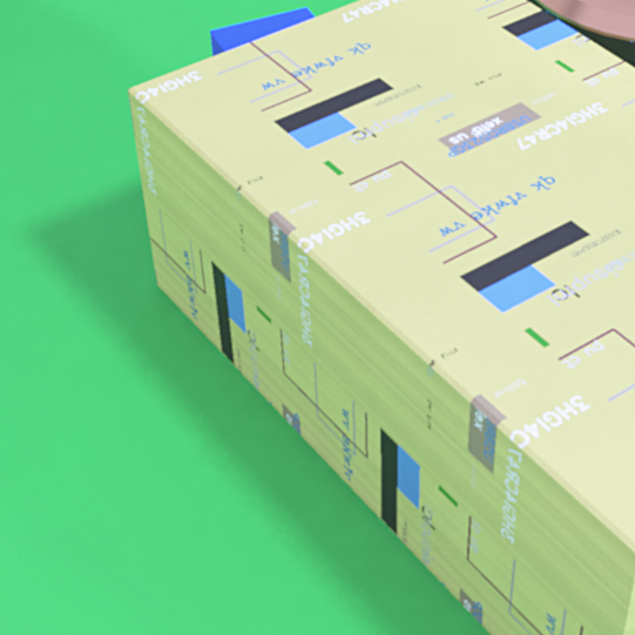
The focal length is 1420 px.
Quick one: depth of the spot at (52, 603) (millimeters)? 292 mm.
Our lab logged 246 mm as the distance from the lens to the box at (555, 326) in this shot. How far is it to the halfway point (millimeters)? 123 mm.
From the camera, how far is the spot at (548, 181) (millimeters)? 277 mm.
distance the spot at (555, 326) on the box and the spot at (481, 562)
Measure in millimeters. 46 mm.
